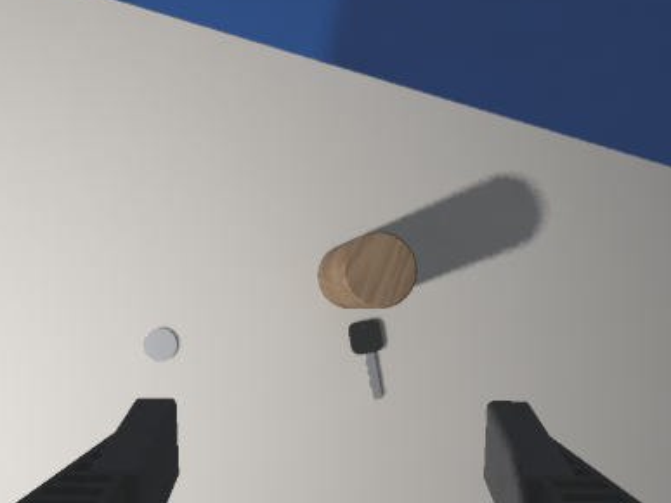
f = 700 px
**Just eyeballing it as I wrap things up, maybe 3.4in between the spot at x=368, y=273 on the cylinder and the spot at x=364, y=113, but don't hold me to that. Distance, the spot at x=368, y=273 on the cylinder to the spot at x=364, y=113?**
6.1in

